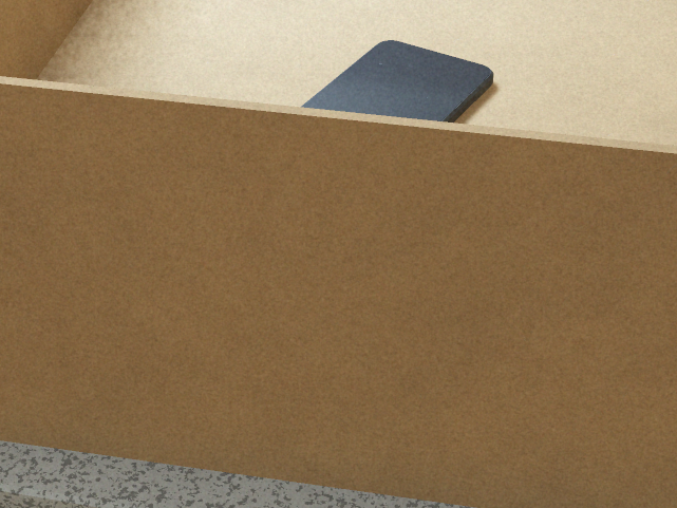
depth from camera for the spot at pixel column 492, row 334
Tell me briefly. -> That's 485 mm.
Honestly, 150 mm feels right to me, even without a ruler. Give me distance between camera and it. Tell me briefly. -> 485 mm or so.
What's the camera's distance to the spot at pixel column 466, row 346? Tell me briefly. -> Approximately 491 mm.
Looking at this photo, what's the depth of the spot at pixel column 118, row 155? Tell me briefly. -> Somewhere near 468 mm.
